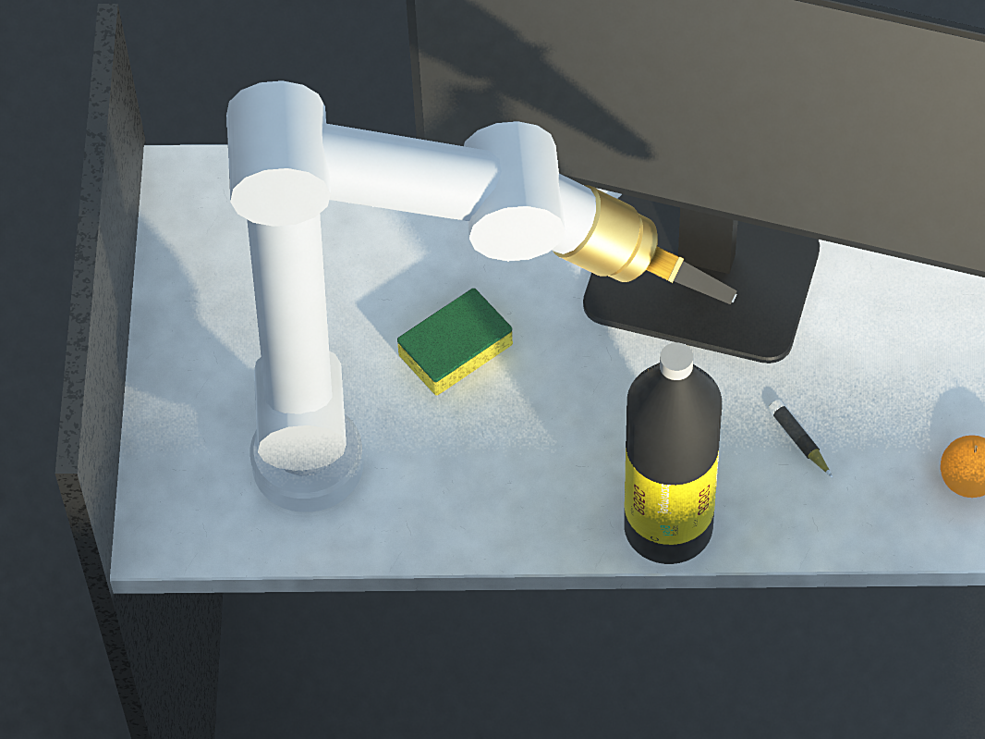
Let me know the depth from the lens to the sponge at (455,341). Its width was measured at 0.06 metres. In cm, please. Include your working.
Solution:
Physical size ~ 6.0 cm (as stated)
Edges: (436, 312), (474, 370)
Apparent size = sqrt((474 - 436)**2 + (370 - 312)**2) = 69 px
Focal length ~ 3120 px
Distance from the camera = focal length * physical size / apparent size = 3120 * 6.0 / 69 = 271.3 cm
